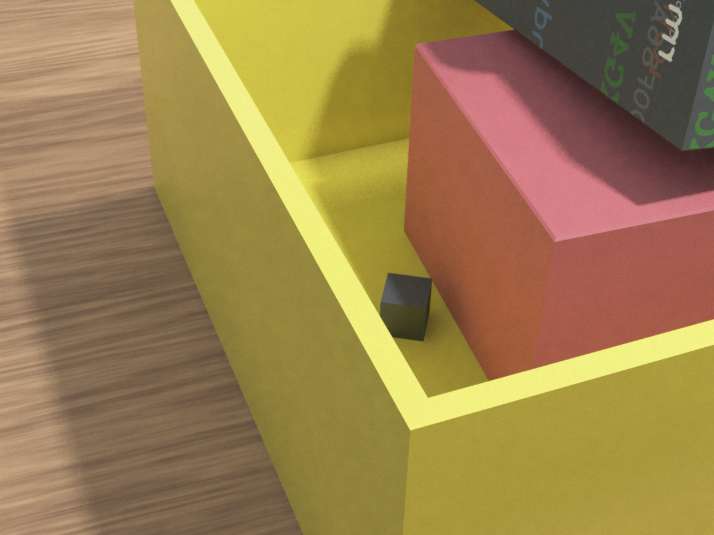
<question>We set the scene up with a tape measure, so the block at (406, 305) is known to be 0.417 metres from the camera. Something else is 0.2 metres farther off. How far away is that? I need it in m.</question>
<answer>That comes to 0.617 metres.</answer>
